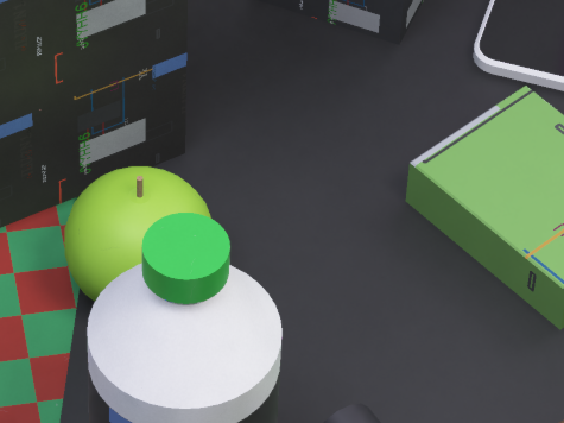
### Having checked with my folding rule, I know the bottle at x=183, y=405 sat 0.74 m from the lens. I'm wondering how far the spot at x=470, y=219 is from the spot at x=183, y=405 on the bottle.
Approx. 0.16 m.

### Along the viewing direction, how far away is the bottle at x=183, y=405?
0.74 m.

